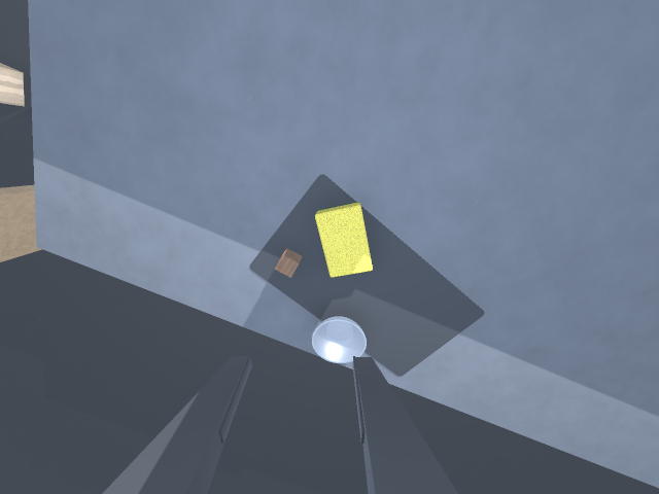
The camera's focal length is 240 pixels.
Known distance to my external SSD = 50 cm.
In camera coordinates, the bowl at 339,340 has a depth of 48.1 cm.
